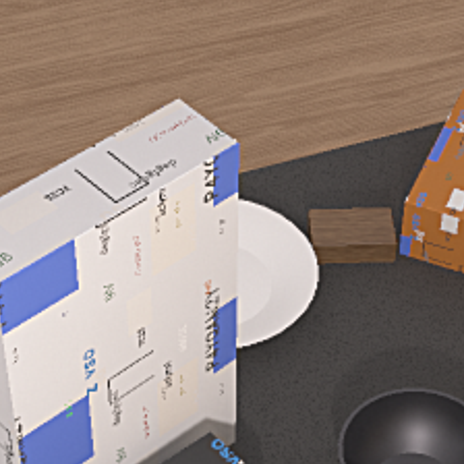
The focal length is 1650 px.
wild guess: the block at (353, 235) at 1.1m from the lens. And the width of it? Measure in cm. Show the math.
Depth ≈ 137.5 cm
Endpoints: (351, 210), (353, 262)
Size in the image = sqrt((353 - 351)^2 + (262 - 210)^2) = 52 px
Real size = depth * size in the image / focal length = 137.5 * 52 / 1650 = 4.3 cm
